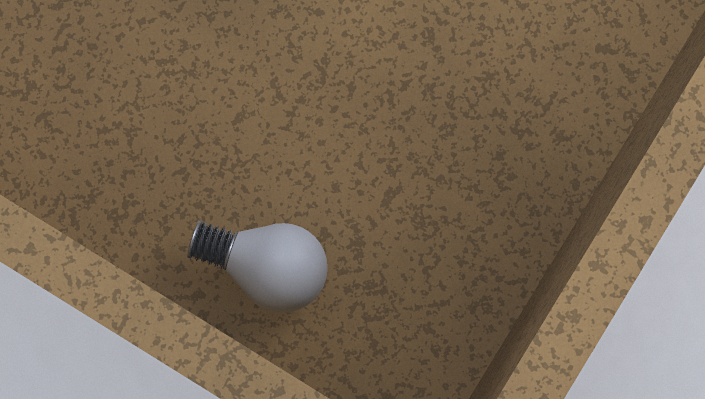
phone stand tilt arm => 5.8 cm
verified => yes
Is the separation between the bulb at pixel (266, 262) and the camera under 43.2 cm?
Nope.
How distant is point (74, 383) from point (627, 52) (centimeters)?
18.9
